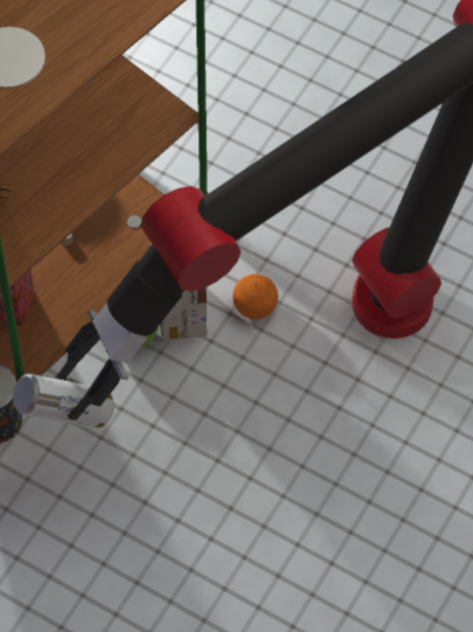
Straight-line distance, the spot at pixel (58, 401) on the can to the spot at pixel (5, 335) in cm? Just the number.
34
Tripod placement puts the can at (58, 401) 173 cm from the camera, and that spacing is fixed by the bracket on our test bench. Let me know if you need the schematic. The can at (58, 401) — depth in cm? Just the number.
173
